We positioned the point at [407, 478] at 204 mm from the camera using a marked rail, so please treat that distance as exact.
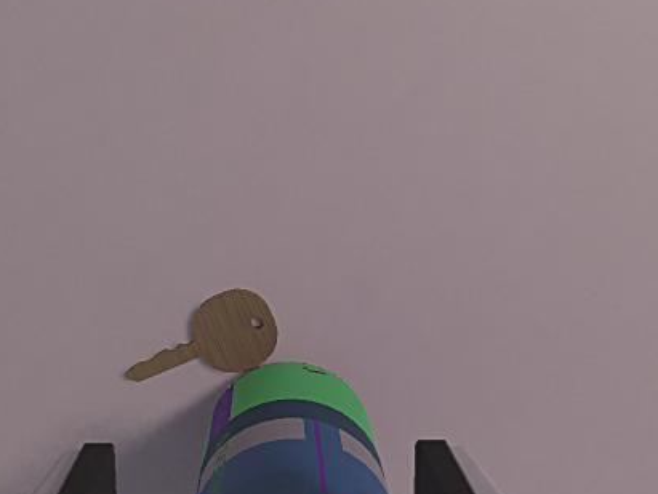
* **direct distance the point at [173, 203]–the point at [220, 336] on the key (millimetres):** 35
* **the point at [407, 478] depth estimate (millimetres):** 204
